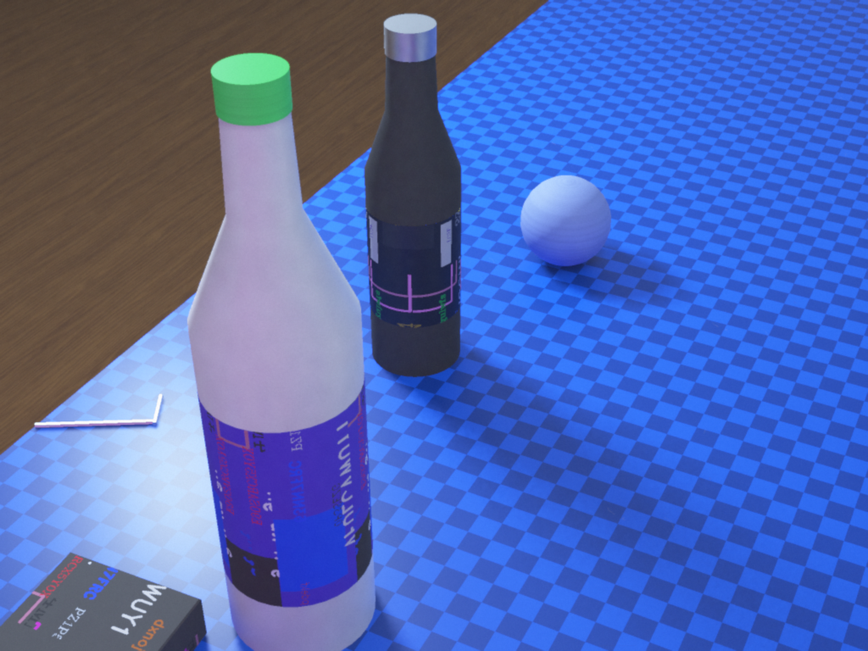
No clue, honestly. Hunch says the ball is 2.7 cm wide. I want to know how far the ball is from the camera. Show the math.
Physical size ≈ 6.5 cm
Edge pixels: (520, 220), (610, 220)
Size in pixels = 610 − 520 = 90 px
Focal length ≈ 1220 px
Depth = focal length × physical size ÷ size in pixels = 1220 × 6.5 ÷ 90 = 88.1 cm
